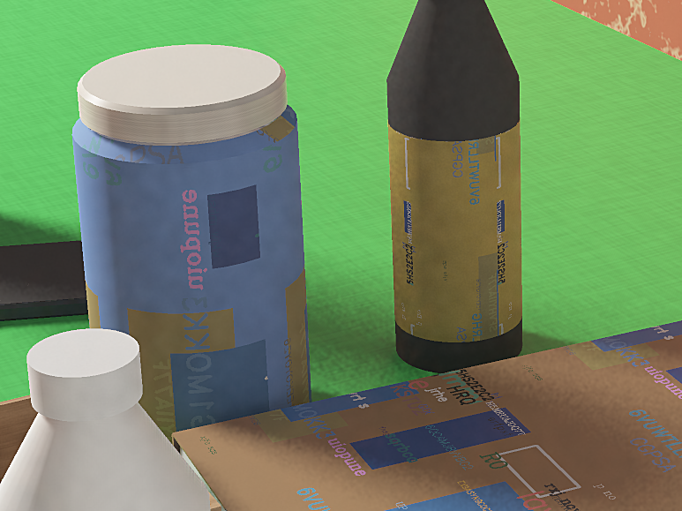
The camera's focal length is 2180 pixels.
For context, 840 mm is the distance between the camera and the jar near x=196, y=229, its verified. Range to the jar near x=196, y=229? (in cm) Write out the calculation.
Depth = 84.0 cm (from the question)
There's nothing to calculate: the depth is 84.0 cm.
